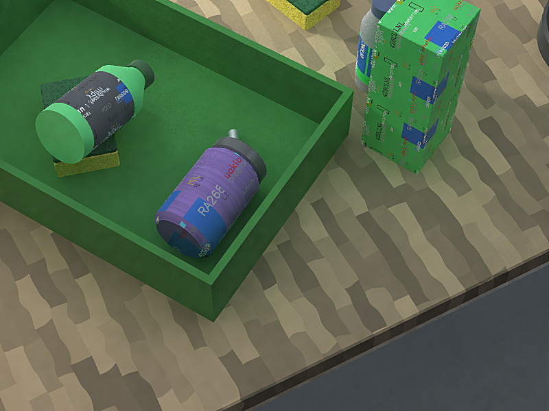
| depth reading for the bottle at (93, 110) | 109.9 cm |
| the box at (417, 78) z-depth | 107.1 cm |
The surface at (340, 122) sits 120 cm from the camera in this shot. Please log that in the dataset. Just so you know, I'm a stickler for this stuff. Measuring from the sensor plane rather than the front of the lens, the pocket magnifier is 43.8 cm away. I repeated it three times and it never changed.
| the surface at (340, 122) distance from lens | 120 cm |
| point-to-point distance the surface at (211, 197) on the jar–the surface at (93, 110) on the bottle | 14.4 cm |
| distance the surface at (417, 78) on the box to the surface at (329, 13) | 26.7 cm |
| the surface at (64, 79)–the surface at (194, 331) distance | 34.5 cm |
